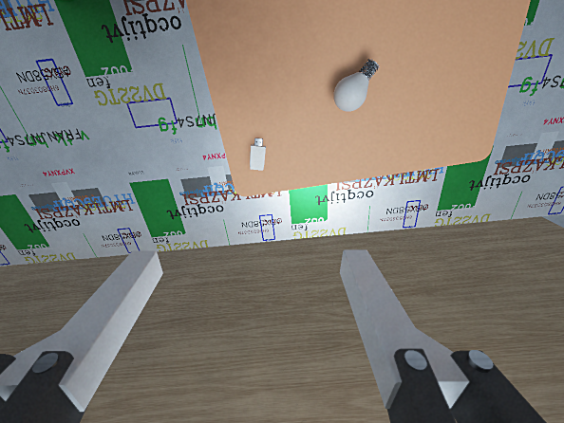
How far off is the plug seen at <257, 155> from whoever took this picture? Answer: 24.2 centimetres
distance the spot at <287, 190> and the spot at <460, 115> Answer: 17.7 centimetres
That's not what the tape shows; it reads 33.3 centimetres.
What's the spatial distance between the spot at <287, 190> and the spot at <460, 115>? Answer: 33.3 centimetres
